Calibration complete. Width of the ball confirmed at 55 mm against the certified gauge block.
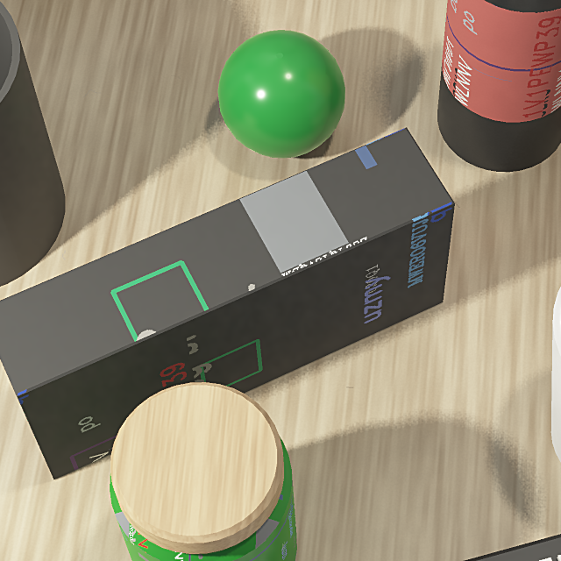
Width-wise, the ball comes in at 55 mm.
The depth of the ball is 663 mm.
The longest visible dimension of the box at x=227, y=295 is 179 mm.
